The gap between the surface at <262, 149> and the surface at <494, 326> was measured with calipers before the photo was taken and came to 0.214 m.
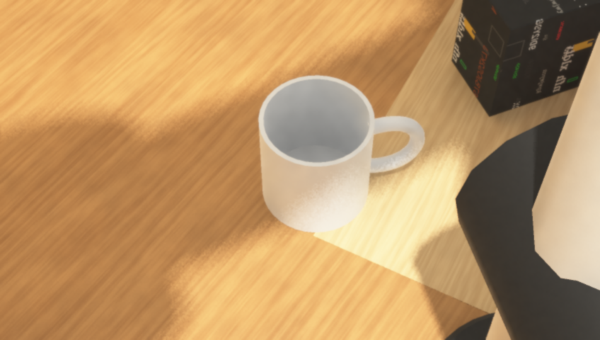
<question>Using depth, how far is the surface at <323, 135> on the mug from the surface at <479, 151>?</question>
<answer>0.115 m.</answer>
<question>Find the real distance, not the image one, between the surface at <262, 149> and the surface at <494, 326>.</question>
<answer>0.214 m.</answer>
